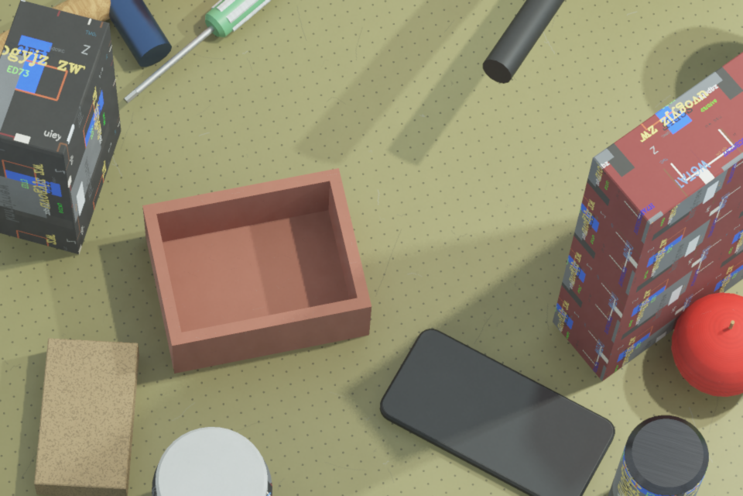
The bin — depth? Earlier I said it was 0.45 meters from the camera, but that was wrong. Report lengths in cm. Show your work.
Real size ≈ 13.7 cm
Edge pixels: (157, 289), (358, 250)
Apparent size = √((358 - 157)² + (289 - 250)²) = 205 px
Focal length ≈ 2980 px
Distance = focal length · real size / apparent size = 2980 · 13.7 / 205 = 199.2 cm
